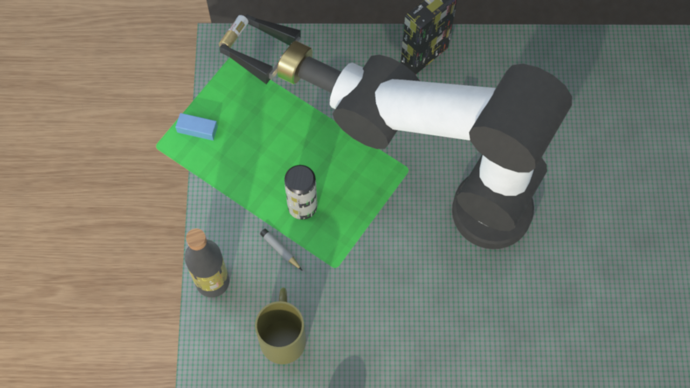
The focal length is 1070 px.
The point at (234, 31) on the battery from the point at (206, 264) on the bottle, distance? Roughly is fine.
Approx. 0.4 meters
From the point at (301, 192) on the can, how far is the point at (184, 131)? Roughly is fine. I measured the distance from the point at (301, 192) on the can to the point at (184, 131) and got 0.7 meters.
0.7 meters
